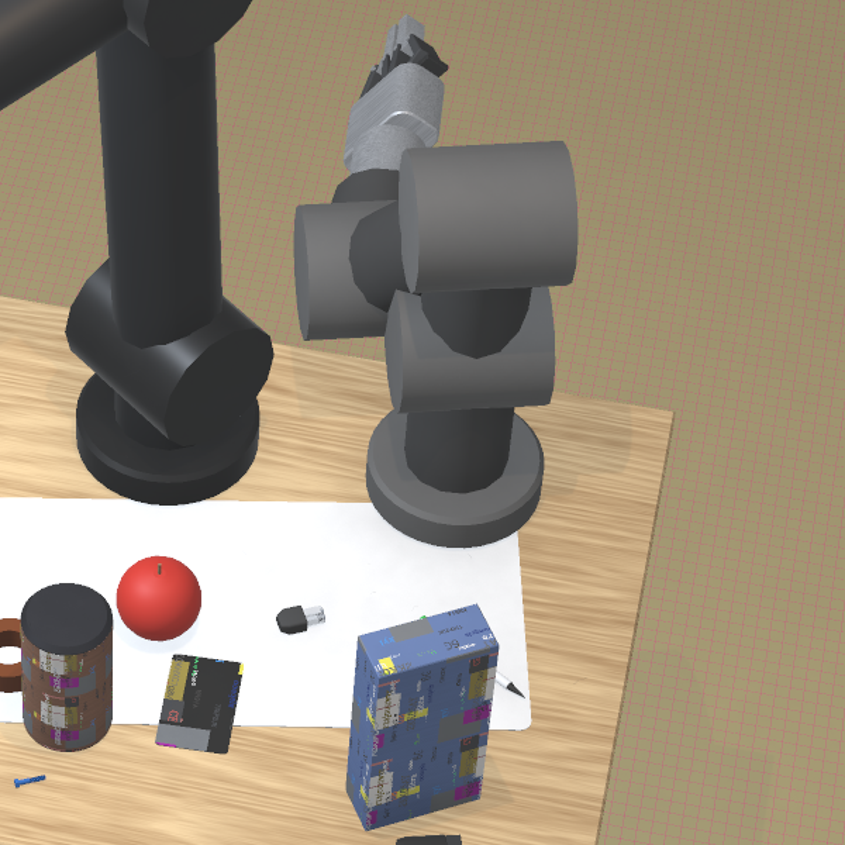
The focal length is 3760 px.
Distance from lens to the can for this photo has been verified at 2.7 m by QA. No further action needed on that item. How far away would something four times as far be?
It works out to 10.8 m.

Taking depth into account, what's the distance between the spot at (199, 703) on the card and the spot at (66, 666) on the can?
0.15 m

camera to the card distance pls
2.81 m.

